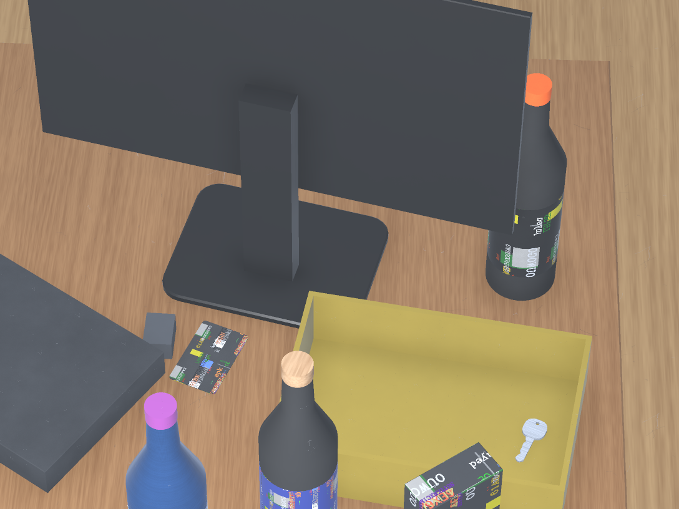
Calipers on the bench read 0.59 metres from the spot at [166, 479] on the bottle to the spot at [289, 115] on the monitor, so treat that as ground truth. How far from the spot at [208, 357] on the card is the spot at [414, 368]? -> 0.3 metres
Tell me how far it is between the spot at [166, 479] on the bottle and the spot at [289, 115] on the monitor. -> Straight line: 0.59 metres.
